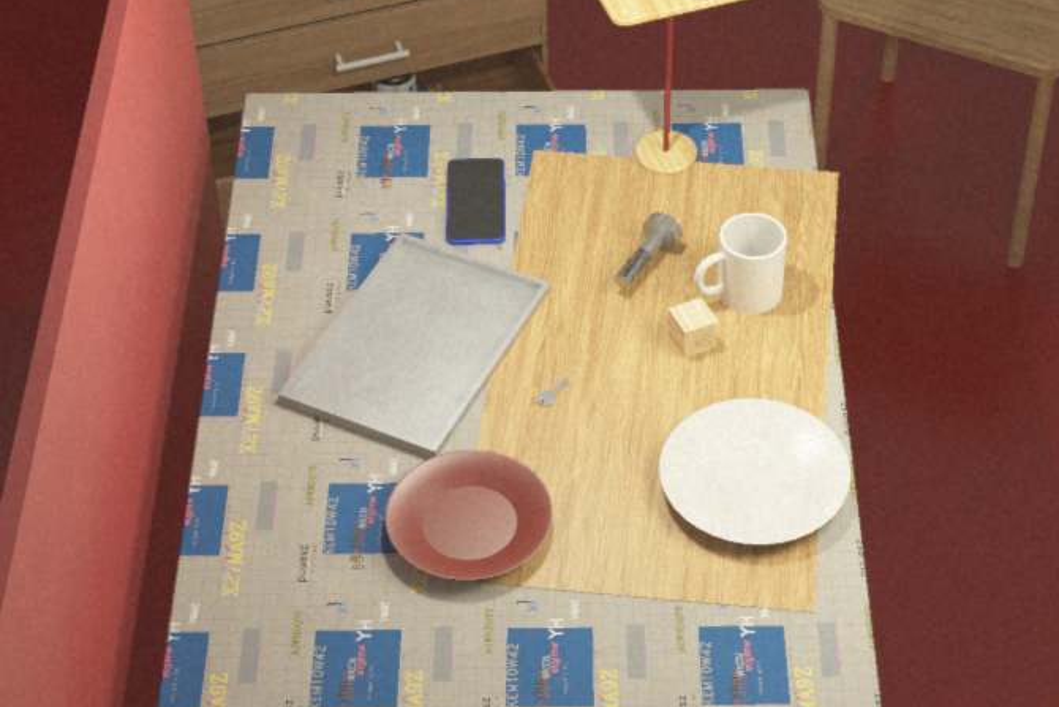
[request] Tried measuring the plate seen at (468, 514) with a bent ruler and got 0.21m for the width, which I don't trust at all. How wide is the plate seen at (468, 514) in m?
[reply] 0.18
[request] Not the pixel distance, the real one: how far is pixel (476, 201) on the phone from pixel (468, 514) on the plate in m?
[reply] 0.49
